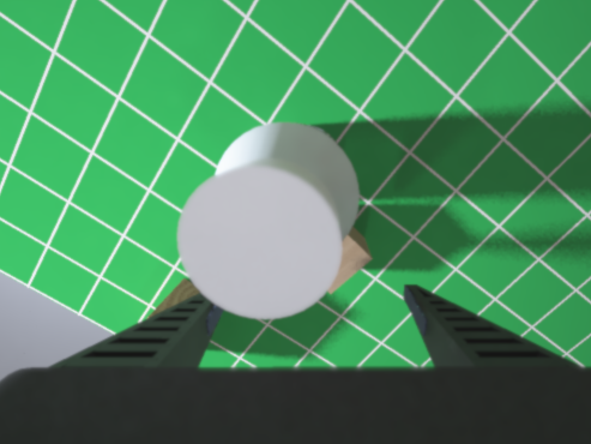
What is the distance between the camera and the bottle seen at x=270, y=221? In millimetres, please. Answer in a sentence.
It's 52 mm away.

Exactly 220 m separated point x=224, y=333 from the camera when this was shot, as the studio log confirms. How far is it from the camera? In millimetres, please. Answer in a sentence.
About 220 mm, going by the photo. Is 220 m a typo?

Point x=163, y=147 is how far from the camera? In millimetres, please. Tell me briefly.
183 mm.

